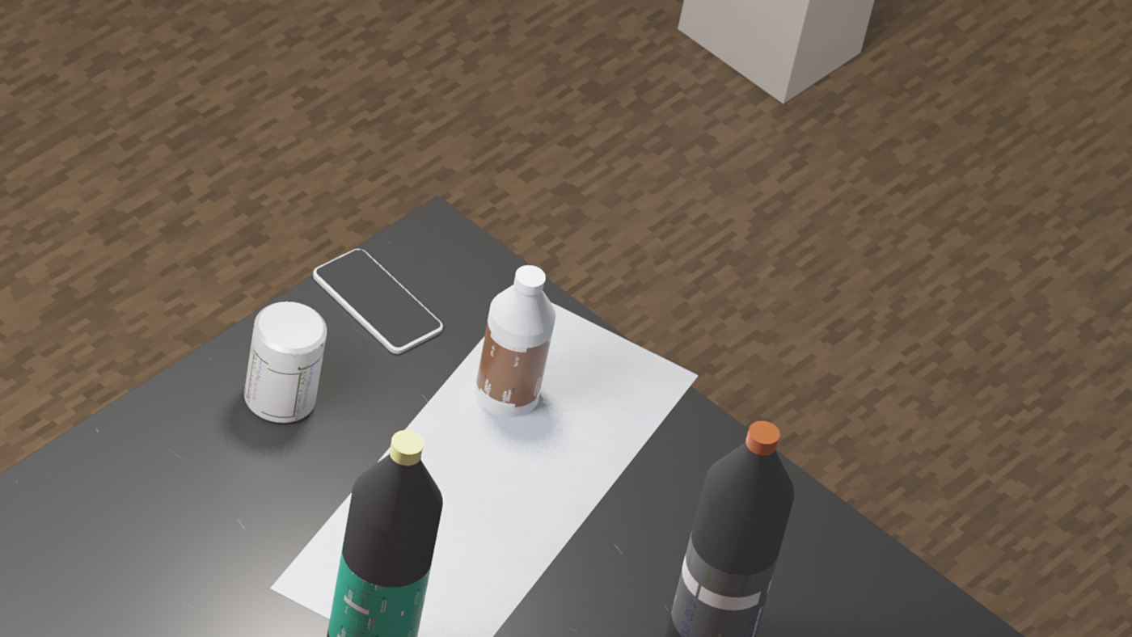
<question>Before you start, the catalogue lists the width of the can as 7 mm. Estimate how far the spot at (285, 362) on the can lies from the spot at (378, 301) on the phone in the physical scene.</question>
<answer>That's roughly 23 cm.</answer>
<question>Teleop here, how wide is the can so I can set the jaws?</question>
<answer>7 mm can't be right. It looks like about 7 cm.</answer>
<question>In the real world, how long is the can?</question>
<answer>Around 13 cm, longest side.</answer>
